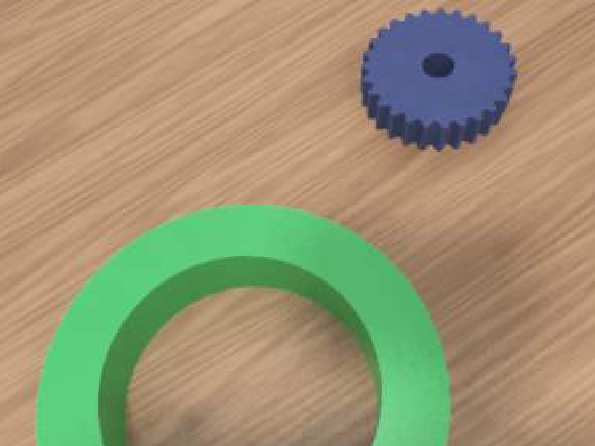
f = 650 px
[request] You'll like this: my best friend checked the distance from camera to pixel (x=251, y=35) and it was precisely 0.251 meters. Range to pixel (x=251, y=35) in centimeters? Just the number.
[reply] 25.1
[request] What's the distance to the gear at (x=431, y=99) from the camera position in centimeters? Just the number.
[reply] 21.5
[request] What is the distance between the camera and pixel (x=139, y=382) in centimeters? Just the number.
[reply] 19.1
